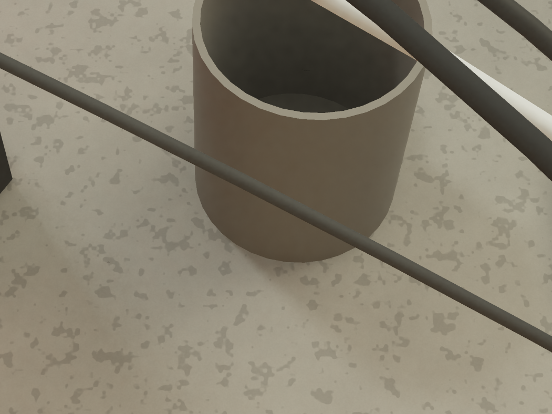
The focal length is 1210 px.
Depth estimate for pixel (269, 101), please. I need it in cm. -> 55.4 cm
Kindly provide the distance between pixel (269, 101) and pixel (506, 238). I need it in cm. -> 12.4 cm
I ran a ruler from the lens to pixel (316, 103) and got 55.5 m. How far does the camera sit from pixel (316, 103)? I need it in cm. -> 55.5 m can't be right. It looks like about 55.5 cm.
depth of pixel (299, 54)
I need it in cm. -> 53.2 cm
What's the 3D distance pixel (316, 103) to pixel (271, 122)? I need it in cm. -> 12.6 cm
